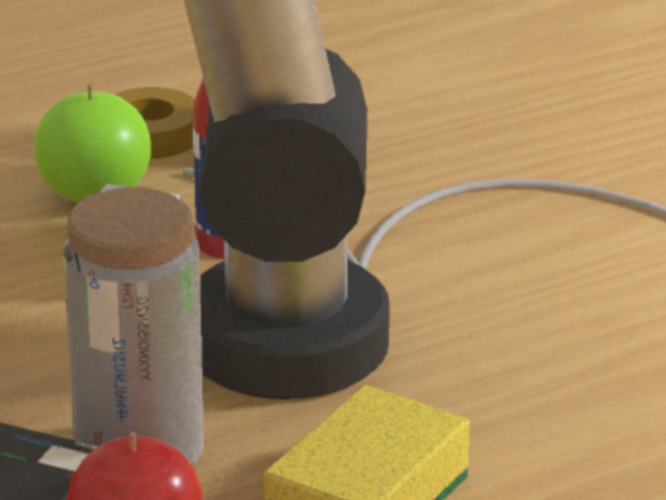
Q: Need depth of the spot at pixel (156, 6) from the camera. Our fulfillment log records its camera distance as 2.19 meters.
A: The answer is 2.19 meters.
